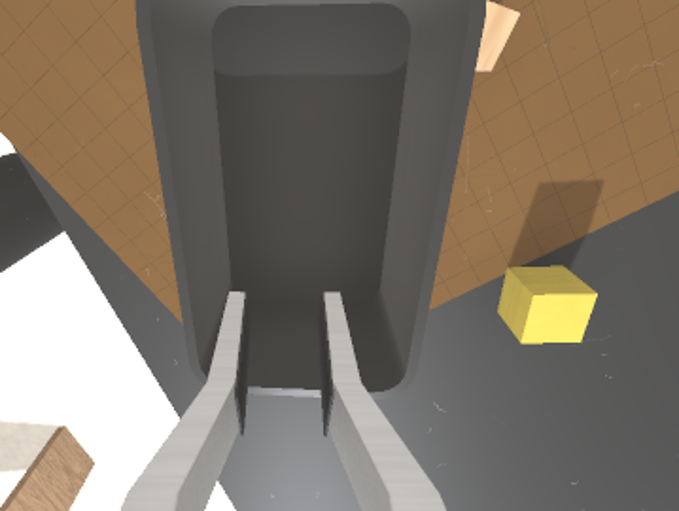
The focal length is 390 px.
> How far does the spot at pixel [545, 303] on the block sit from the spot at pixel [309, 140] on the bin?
6.1 inches
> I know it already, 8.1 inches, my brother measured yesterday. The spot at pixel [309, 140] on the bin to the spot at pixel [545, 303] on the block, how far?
8.1 inches
